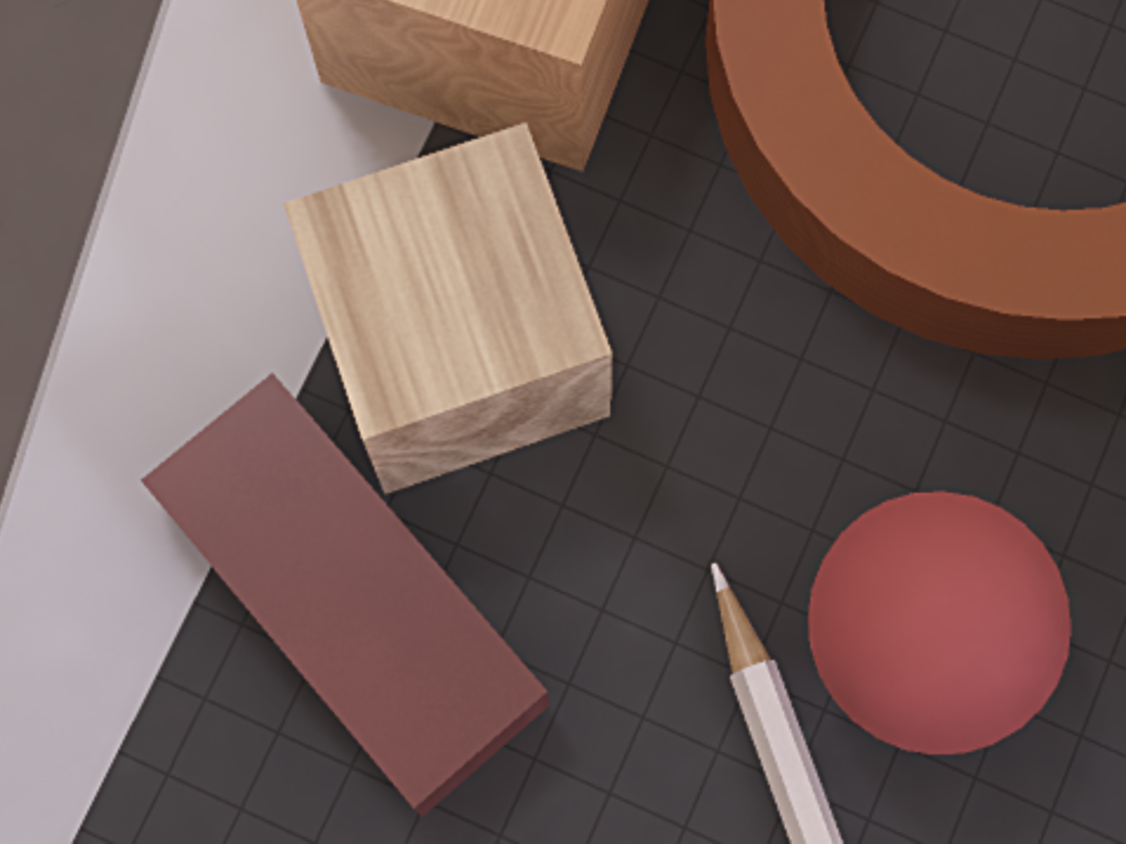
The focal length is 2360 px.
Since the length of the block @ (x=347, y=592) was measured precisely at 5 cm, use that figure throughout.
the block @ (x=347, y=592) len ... 5 cm.
